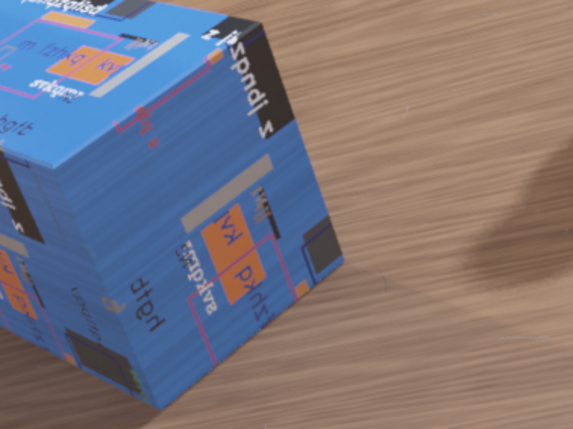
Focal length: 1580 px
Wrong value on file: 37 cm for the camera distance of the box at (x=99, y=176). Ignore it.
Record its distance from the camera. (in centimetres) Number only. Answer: 38.8
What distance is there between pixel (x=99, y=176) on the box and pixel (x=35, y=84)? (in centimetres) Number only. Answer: 4.8
